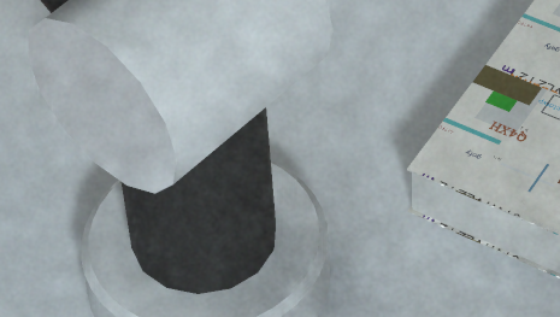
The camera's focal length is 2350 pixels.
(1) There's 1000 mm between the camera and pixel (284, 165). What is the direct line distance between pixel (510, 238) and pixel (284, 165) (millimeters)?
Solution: 106
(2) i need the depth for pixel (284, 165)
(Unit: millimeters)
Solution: 1000
